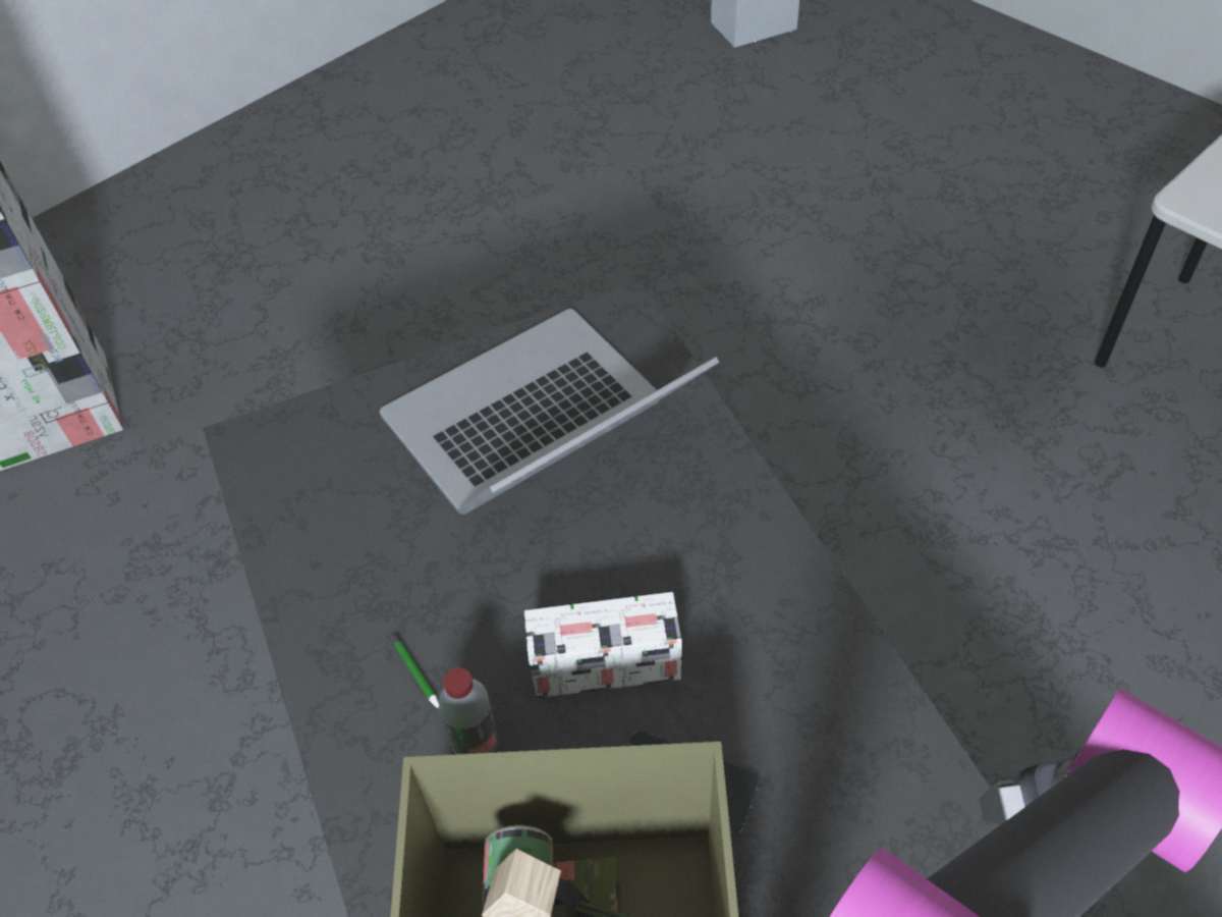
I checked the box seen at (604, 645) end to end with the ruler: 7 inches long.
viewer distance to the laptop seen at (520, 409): 68 inches
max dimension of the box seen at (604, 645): 7 inches
